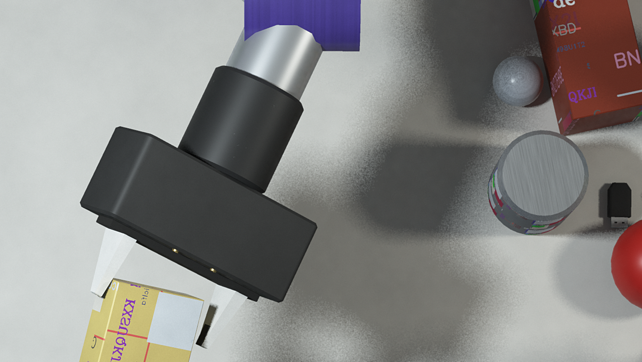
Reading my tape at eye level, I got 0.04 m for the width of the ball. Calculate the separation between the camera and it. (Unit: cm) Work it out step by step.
True size ≈ 4.0 cm, as given
Edge pixels: (500, 98), (535, 63)
Size in the image = √((535 − 500)² + (98 − 63)²) = 49 px
Focal length ≈ 2450 px
Distance = focal length × true size / size in the image = 2450 × 4.0 / 49 = 200.0 cm
